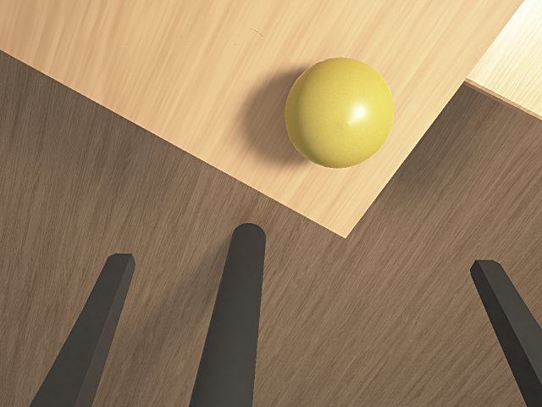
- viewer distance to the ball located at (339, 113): 8.3 inches.
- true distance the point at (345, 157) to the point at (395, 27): 3.9 inches.
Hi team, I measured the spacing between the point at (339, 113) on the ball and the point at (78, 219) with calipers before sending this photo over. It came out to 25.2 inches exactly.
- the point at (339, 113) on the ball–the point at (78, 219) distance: 25.2 inches.
